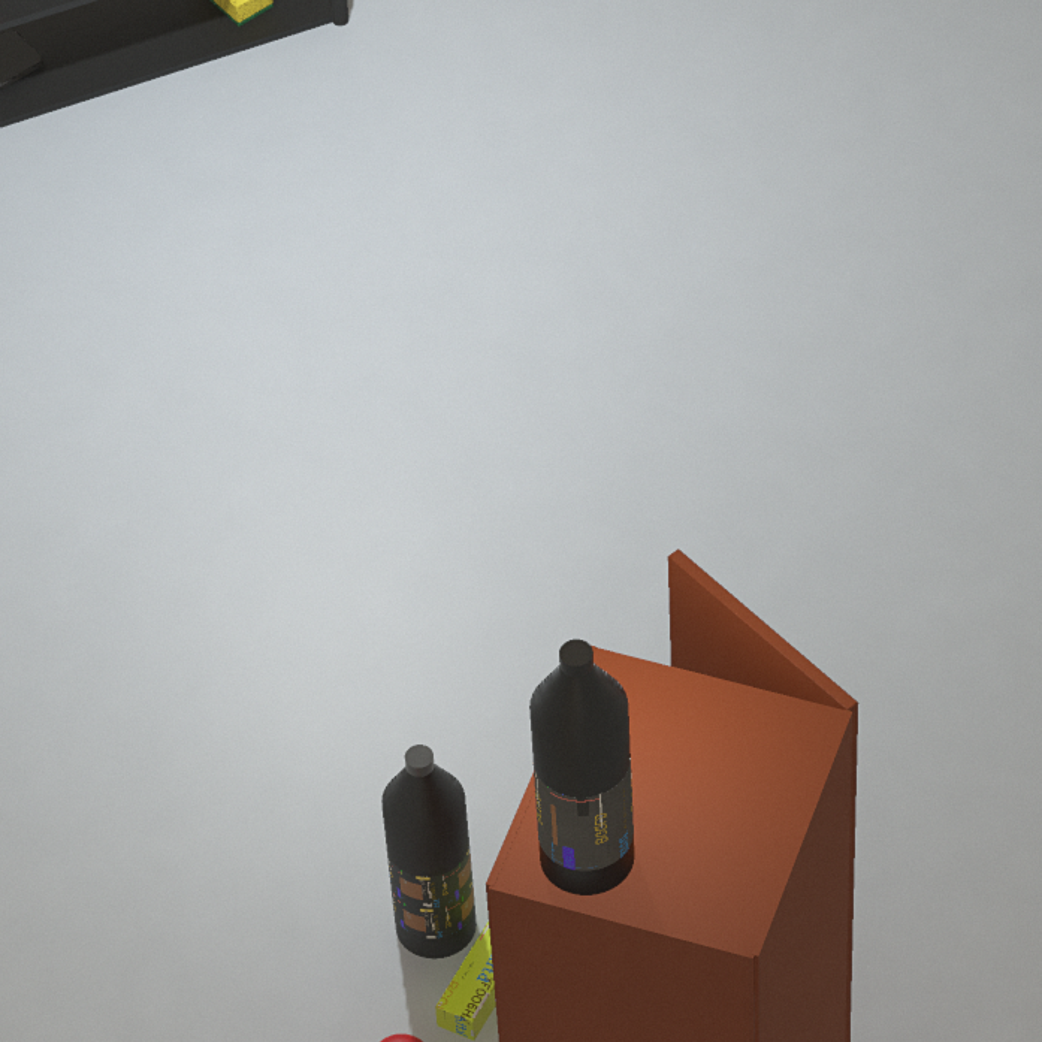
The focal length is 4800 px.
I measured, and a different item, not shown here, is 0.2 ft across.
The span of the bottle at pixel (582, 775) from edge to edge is 0.3 ft.
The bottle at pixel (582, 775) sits 14 ft from the camera.
